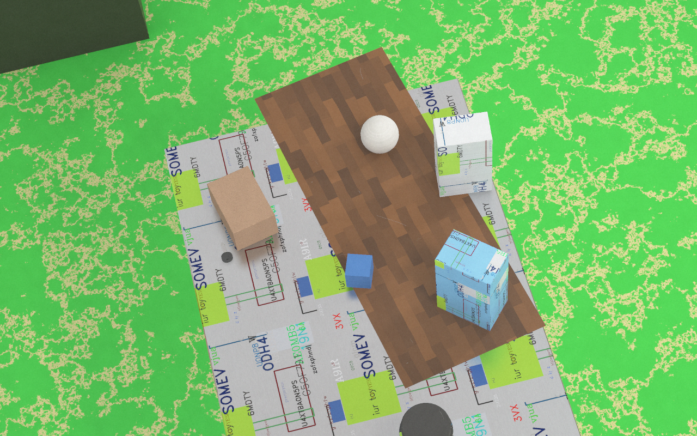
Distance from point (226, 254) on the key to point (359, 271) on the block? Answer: roughly 24 centimeters
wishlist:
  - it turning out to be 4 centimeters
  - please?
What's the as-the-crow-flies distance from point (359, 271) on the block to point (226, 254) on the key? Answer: roughly 24 centimeters
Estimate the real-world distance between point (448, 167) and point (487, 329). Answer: roughly 28 centimeters
